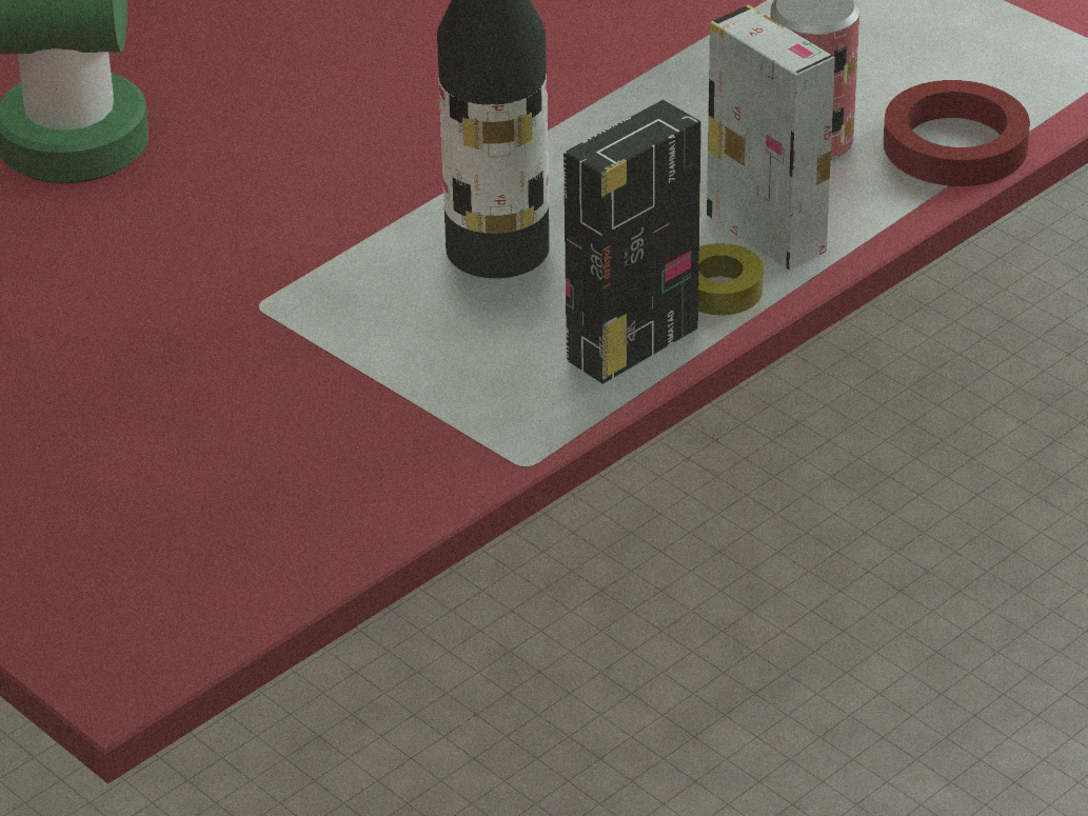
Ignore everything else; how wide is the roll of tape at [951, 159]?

0.11 m

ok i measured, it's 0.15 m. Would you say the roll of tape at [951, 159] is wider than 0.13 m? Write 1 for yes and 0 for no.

1

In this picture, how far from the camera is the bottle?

3.25 m

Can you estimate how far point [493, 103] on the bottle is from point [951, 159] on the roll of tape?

0.52 m

